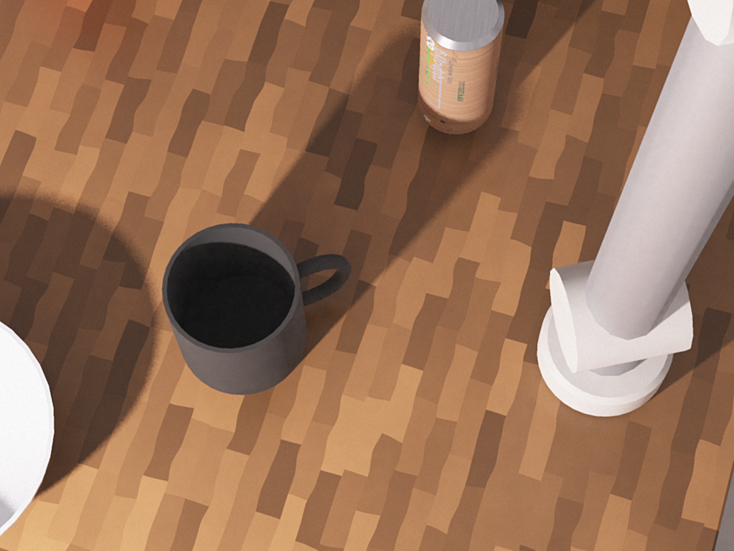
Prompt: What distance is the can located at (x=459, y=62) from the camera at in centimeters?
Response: 109.3

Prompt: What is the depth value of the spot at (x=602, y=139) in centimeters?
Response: 119.8

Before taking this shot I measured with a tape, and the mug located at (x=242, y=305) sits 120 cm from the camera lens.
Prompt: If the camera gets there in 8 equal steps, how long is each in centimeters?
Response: 15

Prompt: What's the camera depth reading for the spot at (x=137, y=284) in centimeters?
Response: 121.1

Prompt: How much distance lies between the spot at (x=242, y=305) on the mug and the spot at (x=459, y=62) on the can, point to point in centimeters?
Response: 23.1

